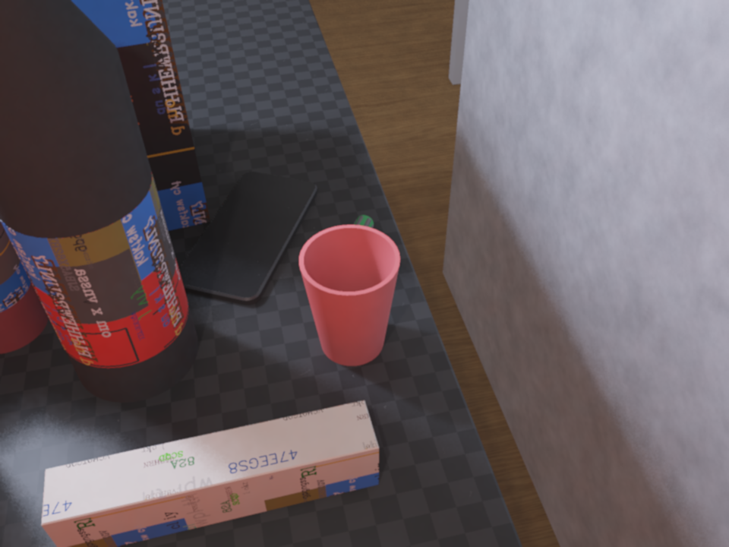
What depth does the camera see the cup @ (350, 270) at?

I'd estimate 51.3 centimetres.

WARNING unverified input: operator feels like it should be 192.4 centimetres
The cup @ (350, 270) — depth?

Close to 51.3 centimetres.

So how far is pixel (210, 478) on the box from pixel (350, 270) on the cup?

Roughly 18 centimetres.

